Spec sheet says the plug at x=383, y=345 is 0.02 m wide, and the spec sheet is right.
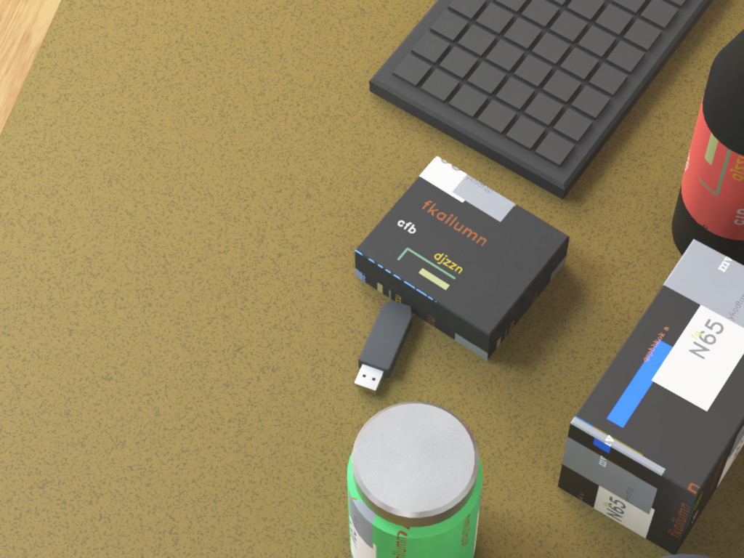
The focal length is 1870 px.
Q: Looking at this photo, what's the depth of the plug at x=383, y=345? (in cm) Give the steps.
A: True size = 2.0 cm (as stated)
Edge pixels: (367, 339), (399, 353)
Size in pixels = √((399 - 367)² + (353 - 339)²) = 35 px
Depth = focal length · true size / size in pixels = 1870 · 2.0 / 35 = 106.9 cm
